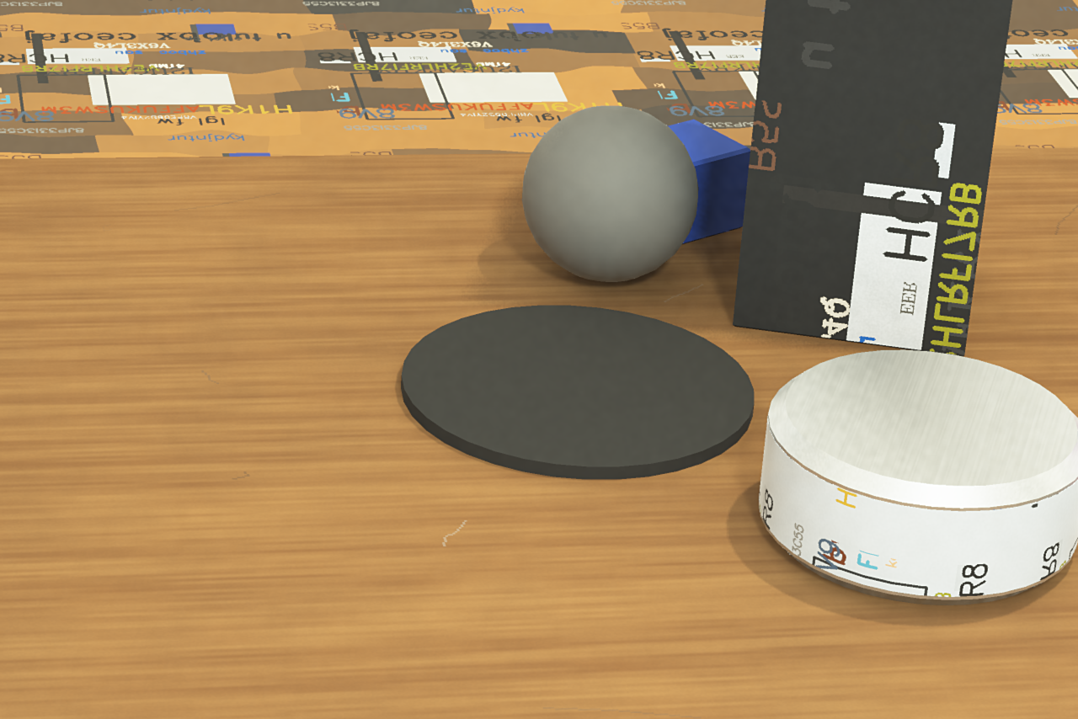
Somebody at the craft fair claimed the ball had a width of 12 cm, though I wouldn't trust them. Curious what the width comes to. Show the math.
Depth ≈ 105.7 cm
Endpoints: (522, 193), (697, 193)
Size in pixels = 697 − 522 = 175 px
Focal length ≈ 3550 px
True size = depth × size in pixels / focal length = 105.7 × 175 / 3550 = 5.2 cm
